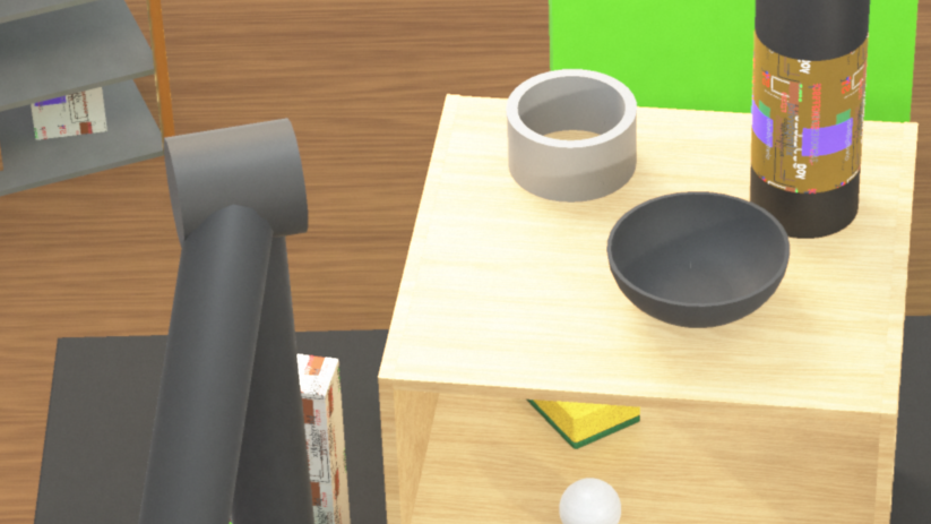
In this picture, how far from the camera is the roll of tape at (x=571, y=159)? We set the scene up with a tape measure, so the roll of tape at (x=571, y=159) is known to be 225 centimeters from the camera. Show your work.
Distance from the camera ≈ 225.0 cm (your figure)
No estimate is needed, so the answer is 225.0 cm.
